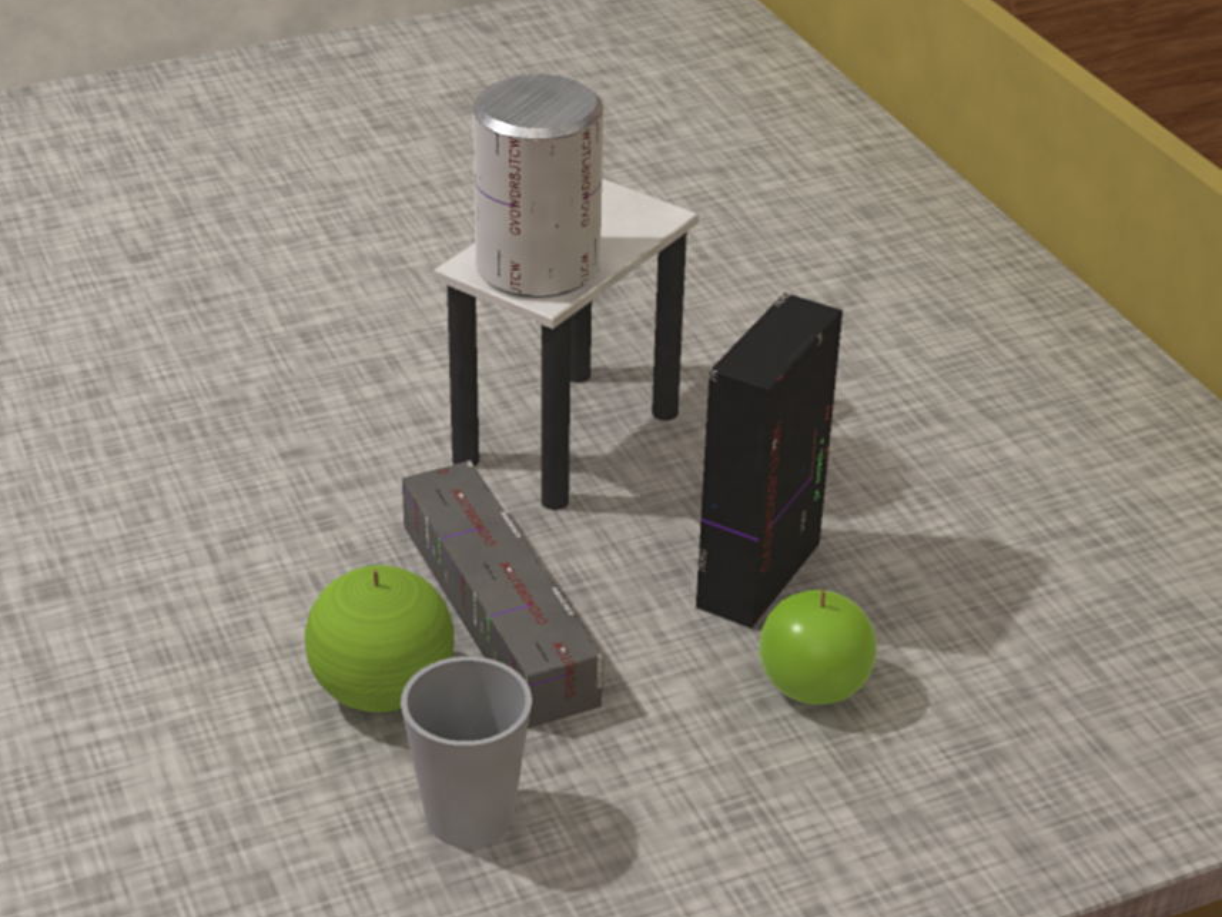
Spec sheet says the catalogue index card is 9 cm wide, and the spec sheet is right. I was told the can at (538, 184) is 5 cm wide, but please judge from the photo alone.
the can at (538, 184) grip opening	7 cm
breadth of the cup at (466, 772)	6 cm
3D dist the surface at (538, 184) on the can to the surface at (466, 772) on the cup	34 cm
